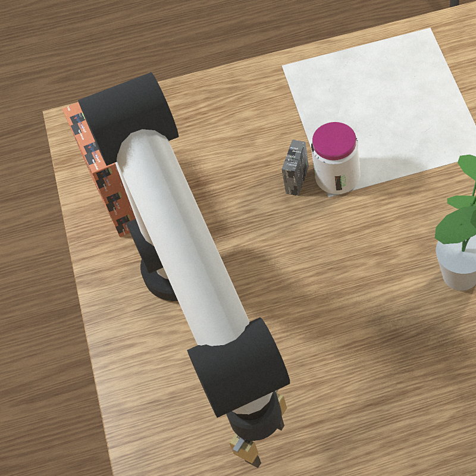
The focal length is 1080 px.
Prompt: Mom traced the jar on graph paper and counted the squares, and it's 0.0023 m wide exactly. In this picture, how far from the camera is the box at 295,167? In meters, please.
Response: About 2.01 m

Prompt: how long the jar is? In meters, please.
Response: About 0.14 m

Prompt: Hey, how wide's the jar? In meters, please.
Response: I think there's been a mix-up: it looks like 0.08 m, not 0.0023 m.

